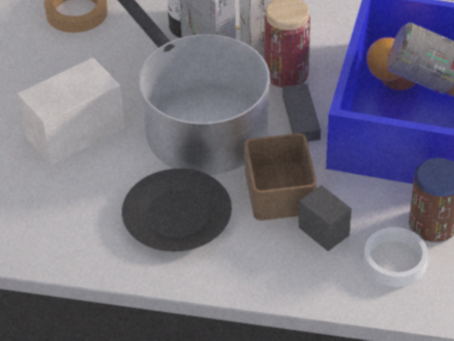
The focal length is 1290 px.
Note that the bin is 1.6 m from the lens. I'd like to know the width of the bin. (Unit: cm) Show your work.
Distance = 160.0 cm, as given
Endpoints: (247, 180), (315, 172)
Size in pixels = √((315 - 247)² + (180 - 172)²) = 68 px
Real size = distance × size in pixels / focal length = 160.0 × 68 / 1290 = 8.4 cm
